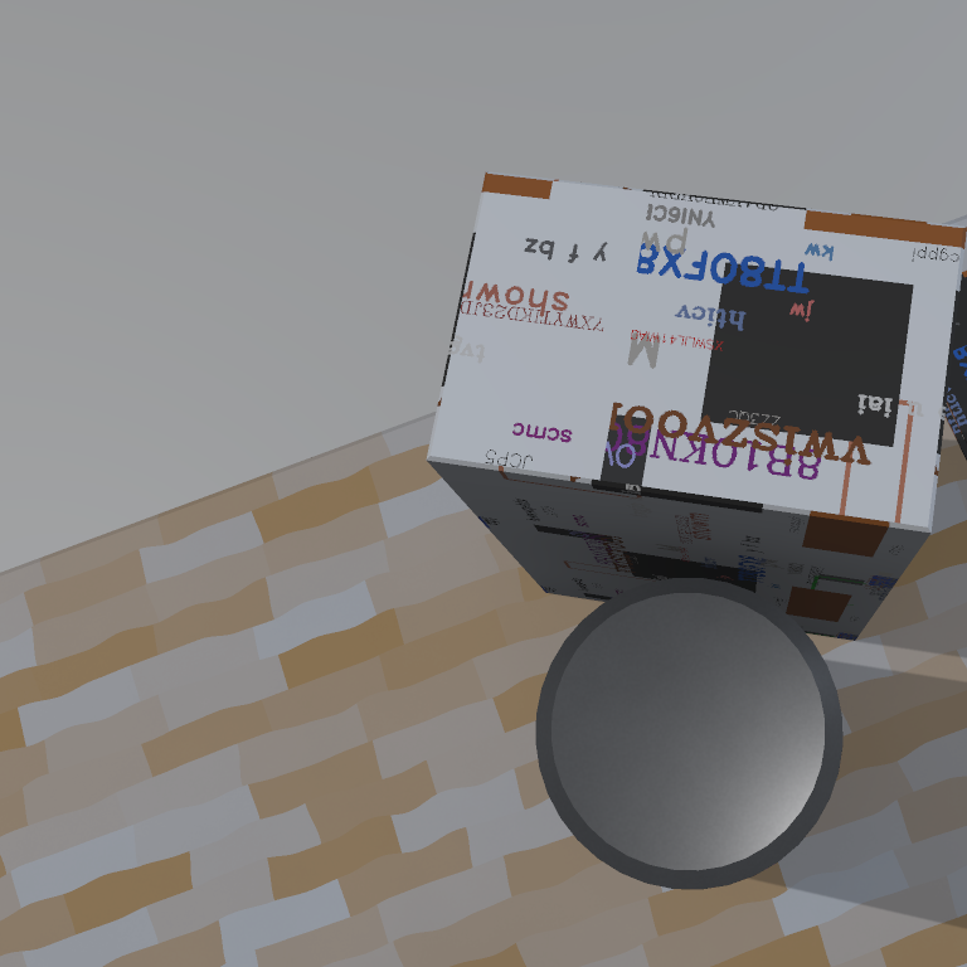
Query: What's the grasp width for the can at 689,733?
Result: 65 mm.
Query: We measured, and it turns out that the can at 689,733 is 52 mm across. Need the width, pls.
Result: 52 mm.
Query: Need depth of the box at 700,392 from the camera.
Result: 202 mm.
